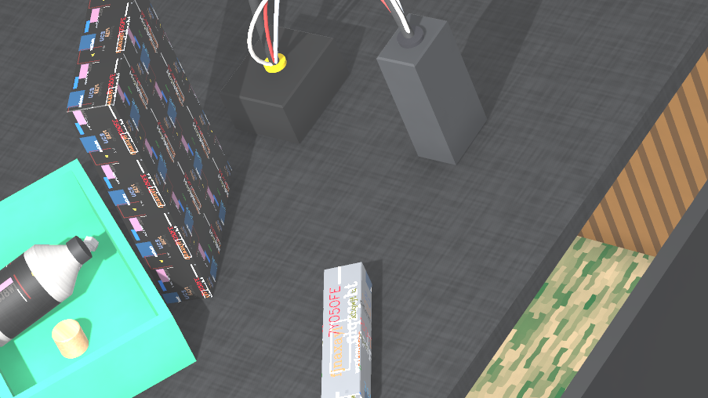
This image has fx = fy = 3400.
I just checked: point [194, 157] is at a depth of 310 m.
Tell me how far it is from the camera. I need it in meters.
It looks closer to 3.7 m, so I'd double-check that 310 m.
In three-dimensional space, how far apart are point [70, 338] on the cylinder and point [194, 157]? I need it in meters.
0.24 m
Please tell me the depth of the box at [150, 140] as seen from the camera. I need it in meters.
3.57 m
